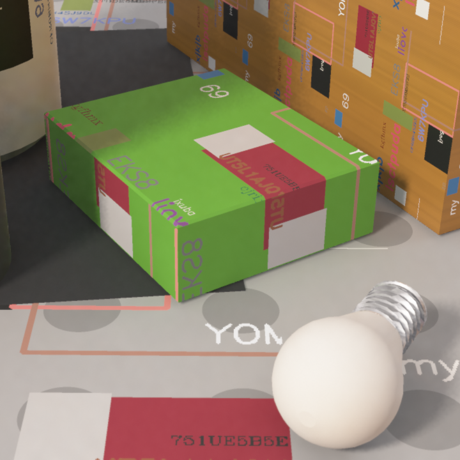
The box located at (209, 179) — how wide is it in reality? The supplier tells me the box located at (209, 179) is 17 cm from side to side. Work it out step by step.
Real size = 17.0 cm (as stated)
Answer: 17.0 cm
